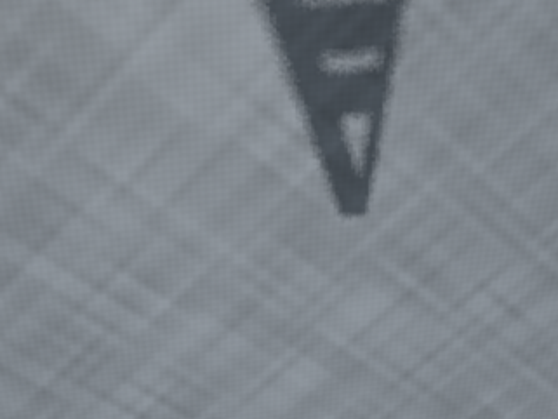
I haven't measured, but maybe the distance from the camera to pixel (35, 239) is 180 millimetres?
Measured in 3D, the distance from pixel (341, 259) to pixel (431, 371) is 29 millimetres.
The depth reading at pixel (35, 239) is 130 millimetres.
